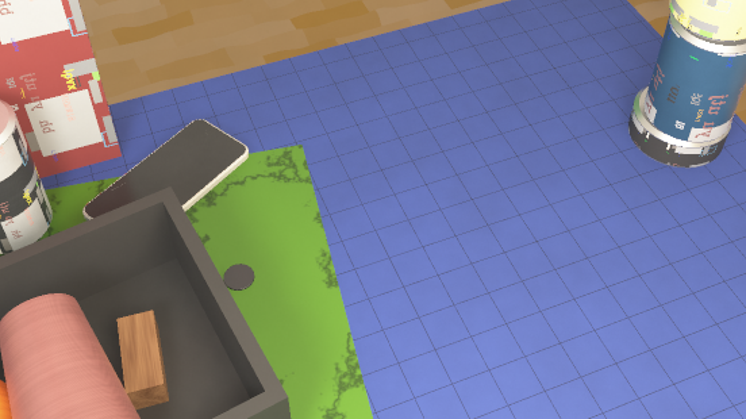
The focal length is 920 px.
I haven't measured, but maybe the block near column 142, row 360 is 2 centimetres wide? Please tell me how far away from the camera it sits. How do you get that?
Real size ≈ 2.7 cm
Opposite edges: (122, 362), (161, 357)
Apparent size = sqrt((161 - 122)^2 + (362 - 357)^2) = 39 px
Depth = focal length * real size / apparent size = 920 * 2.7 / 39 = 63.7 cm
